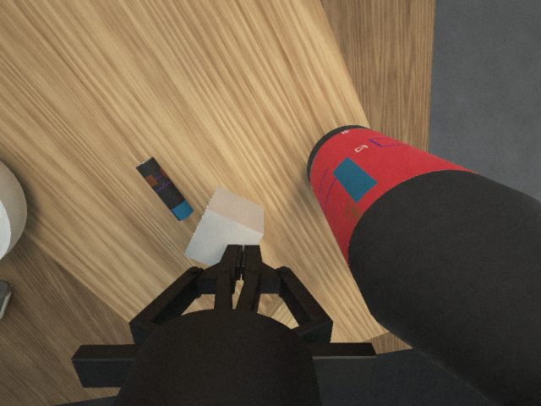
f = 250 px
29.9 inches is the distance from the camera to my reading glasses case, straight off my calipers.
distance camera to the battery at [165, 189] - 7.3 inches
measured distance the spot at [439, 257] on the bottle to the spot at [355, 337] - 10.1 inches
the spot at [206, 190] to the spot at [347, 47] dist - 5.5 inches
